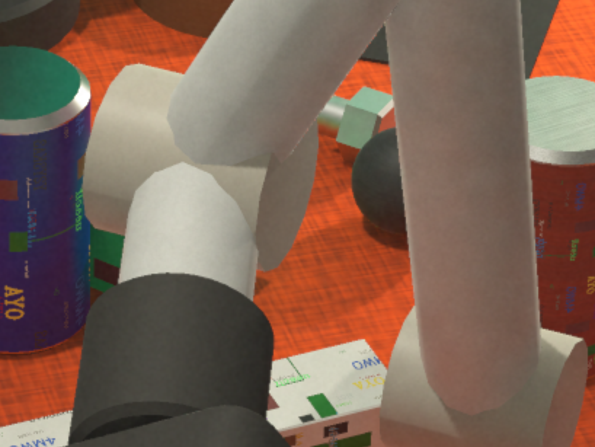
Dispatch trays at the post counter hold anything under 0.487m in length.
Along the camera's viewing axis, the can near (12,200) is 1.524m out.
